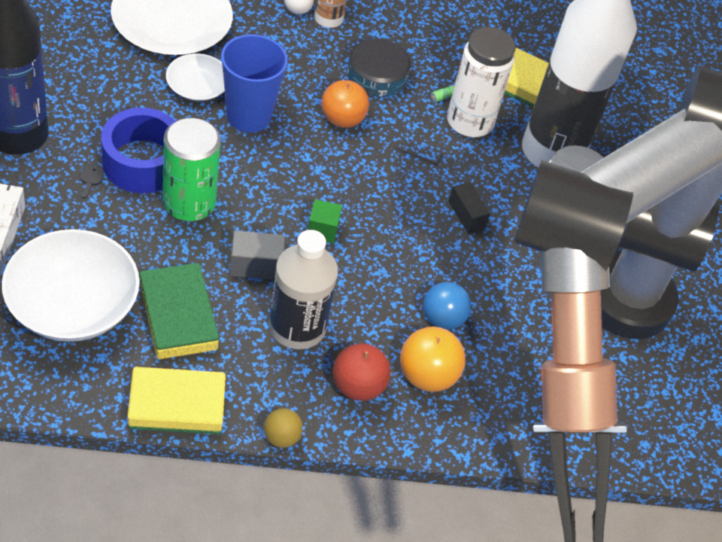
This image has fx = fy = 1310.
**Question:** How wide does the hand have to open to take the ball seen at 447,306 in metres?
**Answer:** approximately 0.05 m

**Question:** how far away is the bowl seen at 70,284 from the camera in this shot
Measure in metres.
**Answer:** approximately 1.54 m

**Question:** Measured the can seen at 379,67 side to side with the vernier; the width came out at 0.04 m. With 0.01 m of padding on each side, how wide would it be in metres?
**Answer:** 0.06 m

